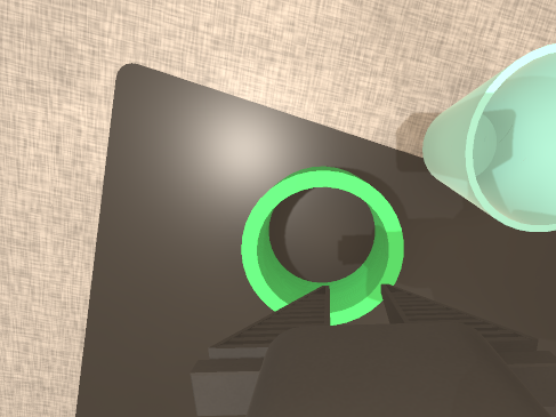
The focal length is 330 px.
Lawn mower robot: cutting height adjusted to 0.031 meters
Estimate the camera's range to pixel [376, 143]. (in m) 0.218 meters
